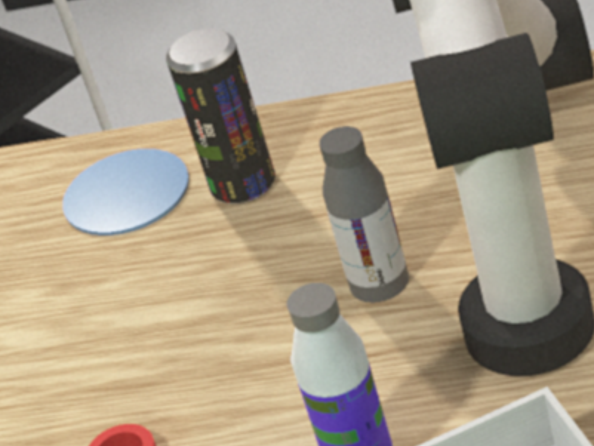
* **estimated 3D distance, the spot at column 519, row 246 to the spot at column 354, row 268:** 163 mm
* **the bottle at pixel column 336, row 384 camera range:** 1136 mm
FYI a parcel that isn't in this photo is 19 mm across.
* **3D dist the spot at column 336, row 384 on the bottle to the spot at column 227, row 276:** 274 mm
